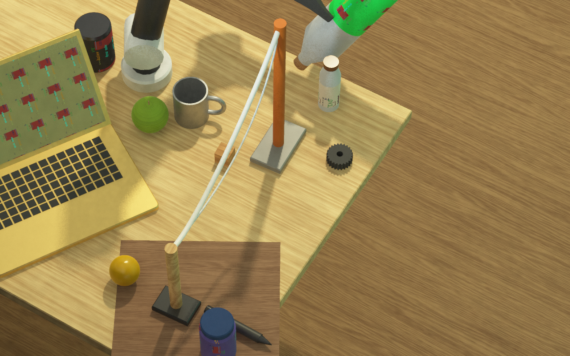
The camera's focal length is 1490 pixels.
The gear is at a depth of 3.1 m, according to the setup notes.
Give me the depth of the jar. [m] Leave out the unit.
2.75
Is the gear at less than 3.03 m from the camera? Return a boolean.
False
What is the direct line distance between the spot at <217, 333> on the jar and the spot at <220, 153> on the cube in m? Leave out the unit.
0.48
